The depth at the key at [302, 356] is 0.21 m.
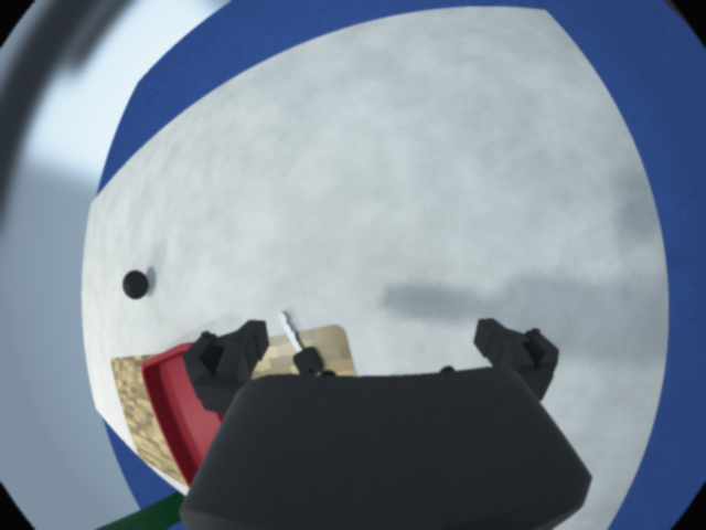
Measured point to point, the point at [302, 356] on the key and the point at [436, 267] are 0.13 m apart.
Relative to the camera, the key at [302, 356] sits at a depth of 0.21 m.
